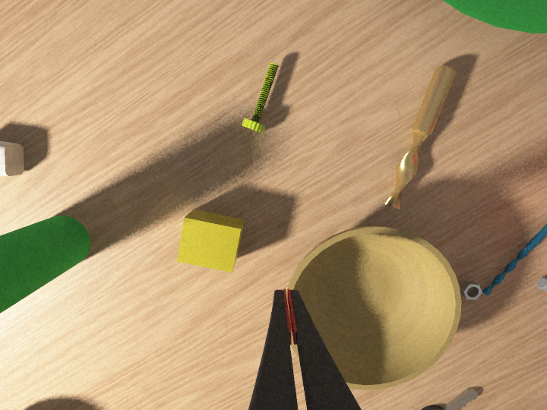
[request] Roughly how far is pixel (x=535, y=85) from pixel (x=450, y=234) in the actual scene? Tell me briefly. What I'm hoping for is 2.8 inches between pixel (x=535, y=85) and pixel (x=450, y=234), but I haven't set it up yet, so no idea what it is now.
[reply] Around 3.5 inches.
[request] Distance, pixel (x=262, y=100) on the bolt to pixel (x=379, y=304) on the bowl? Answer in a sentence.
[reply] I get 5.3 inches.
